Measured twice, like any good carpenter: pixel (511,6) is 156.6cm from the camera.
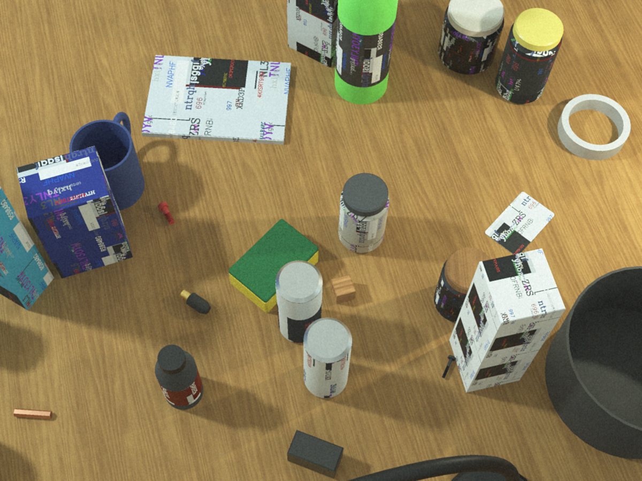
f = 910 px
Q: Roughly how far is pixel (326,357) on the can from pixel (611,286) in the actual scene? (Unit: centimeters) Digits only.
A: 41.4
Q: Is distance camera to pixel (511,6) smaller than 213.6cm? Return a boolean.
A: true
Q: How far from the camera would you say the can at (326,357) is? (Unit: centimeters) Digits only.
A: 111
